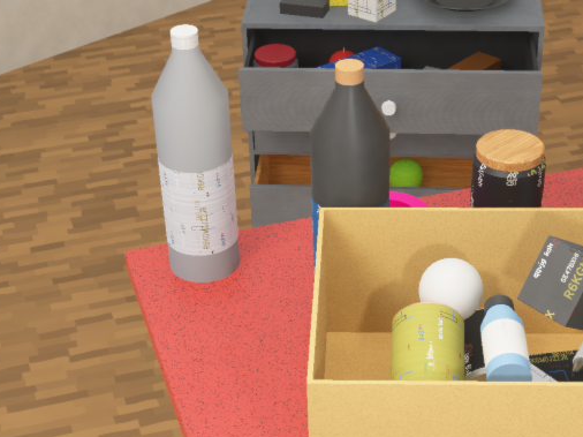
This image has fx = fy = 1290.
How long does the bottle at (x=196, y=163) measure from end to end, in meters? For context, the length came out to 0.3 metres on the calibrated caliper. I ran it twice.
0.3 metres
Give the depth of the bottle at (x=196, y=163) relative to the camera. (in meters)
1.4 metres
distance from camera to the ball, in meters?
1.2 metres
